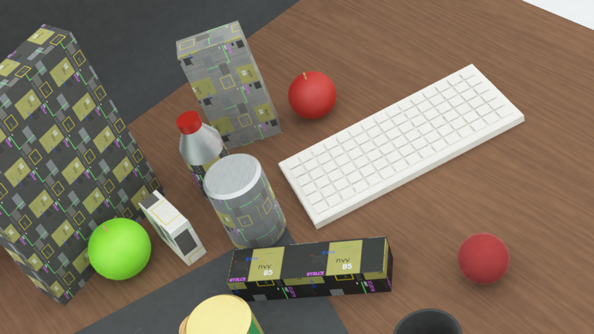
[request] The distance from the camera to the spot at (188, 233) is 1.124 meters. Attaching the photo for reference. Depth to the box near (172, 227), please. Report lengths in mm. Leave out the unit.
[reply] 1111
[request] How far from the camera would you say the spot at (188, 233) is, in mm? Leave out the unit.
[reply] 1124
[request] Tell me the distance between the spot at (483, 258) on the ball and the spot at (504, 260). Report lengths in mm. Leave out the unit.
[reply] 24
